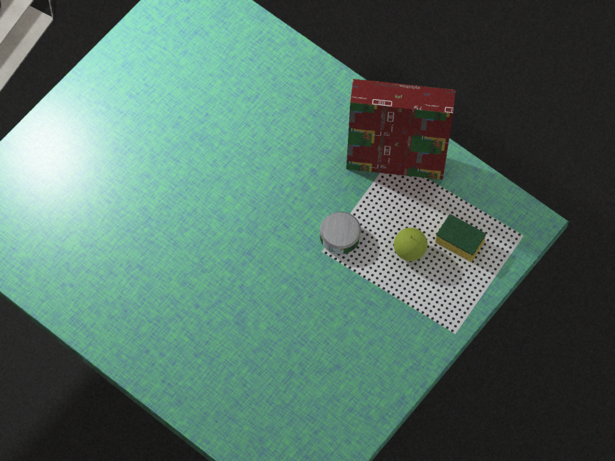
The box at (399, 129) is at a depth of 396 cm.
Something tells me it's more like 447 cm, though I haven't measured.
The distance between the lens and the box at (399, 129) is 396 cm.
